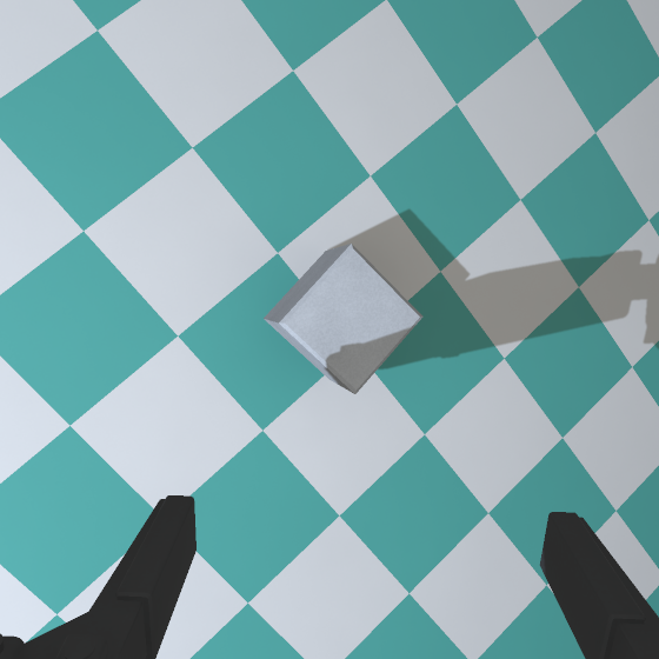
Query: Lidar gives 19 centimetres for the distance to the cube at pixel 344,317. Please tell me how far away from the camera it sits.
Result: 19 centimetres
